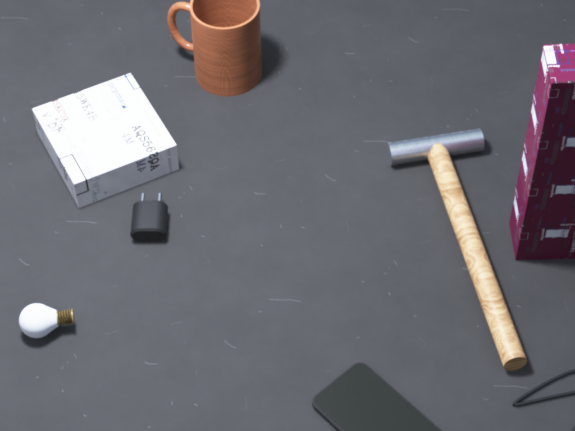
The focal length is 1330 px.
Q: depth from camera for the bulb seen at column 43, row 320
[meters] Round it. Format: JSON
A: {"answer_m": 1.4}
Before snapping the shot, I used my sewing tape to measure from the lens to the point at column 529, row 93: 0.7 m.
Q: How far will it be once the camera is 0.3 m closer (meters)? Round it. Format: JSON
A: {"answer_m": 0.4}
